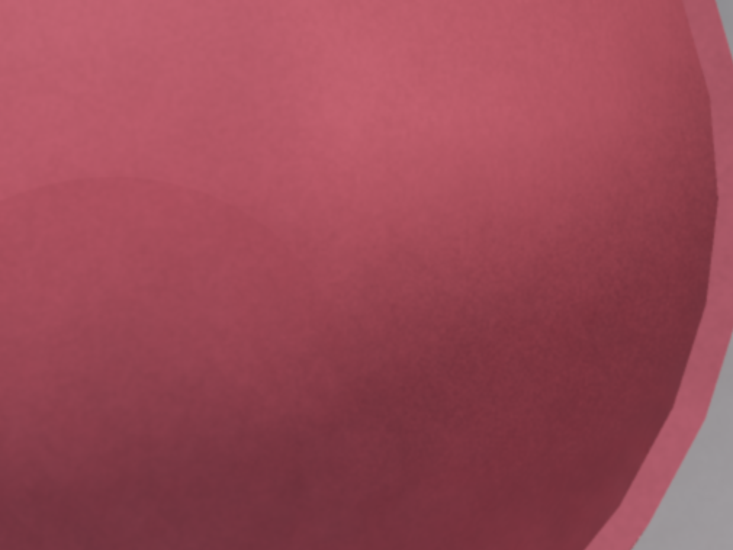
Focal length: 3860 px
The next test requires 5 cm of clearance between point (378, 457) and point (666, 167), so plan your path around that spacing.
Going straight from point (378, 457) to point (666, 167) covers 4 cm.
